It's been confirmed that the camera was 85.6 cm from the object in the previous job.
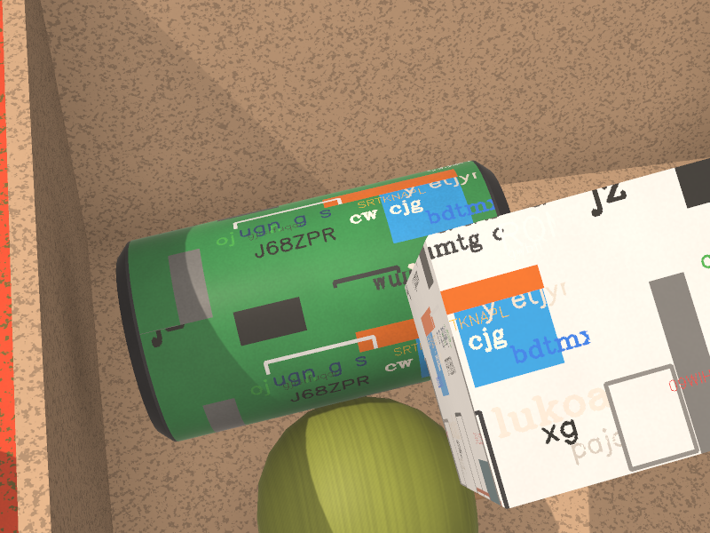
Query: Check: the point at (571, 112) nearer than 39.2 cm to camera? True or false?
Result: False
